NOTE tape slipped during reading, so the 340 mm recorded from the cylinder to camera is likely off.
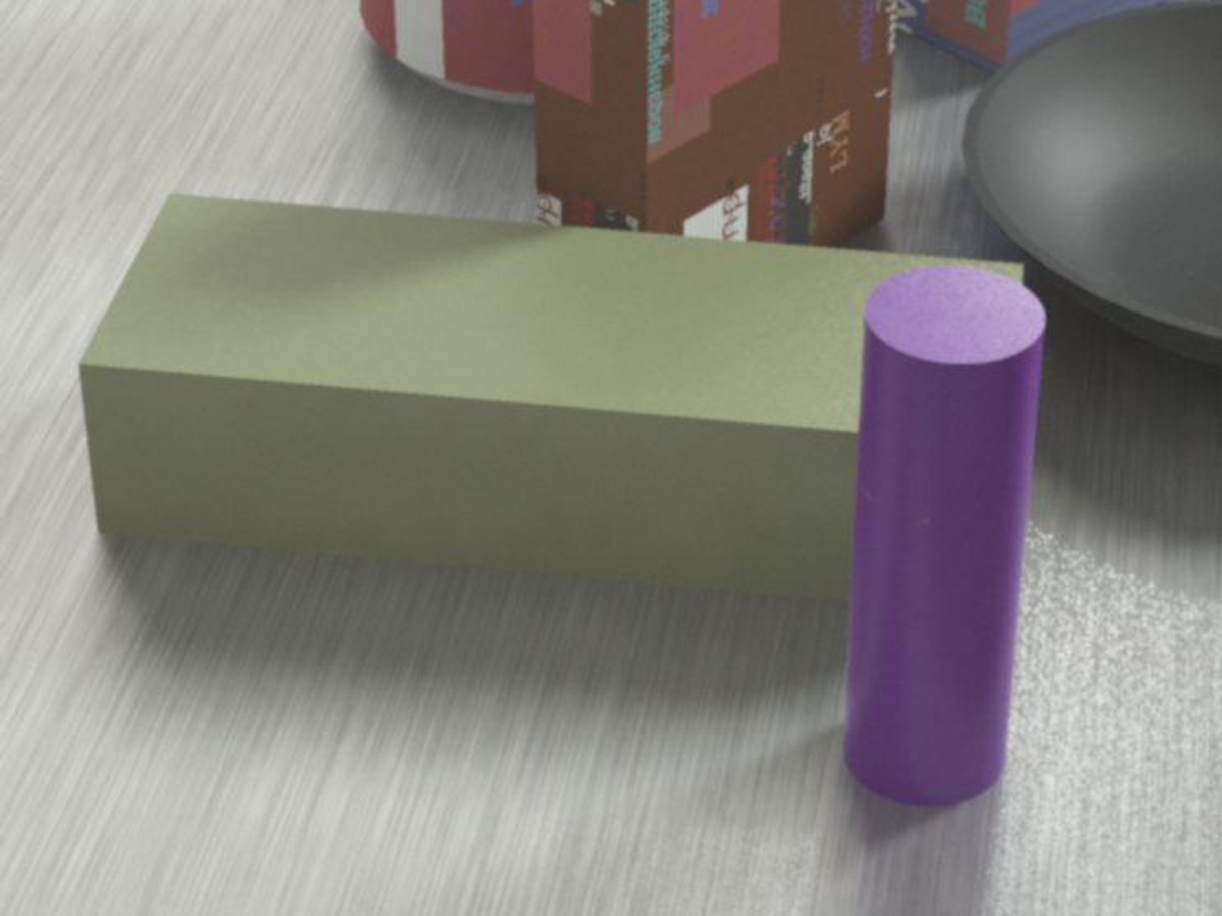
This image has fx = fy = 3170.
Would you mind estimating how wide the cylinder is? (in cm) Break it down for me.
Depth ≈ 48.5 cm
Endpoints: (855, 528), (1023, 543)
Size in the image = sqrt((1023 - 855)^2 + (543 - 528)^2) = 169 px
Actual size = depth * size in the image / focal length = 48.5 * 169 / 3170 = 2.6 cm
